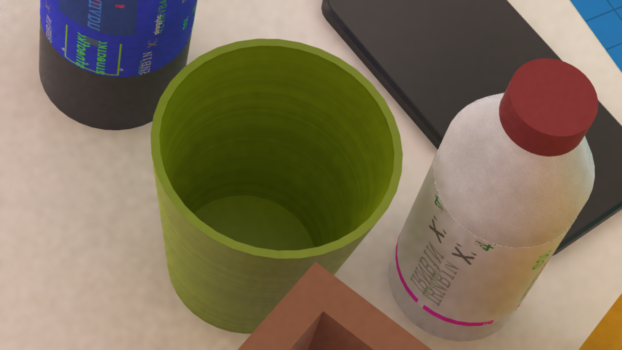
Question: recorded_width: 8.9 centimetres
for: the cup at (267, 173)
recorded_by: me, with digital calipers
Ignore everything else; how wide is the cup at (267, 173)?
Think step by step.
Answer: Actual span = 8.9 cm (your figure)
Answer: 8.9 cm
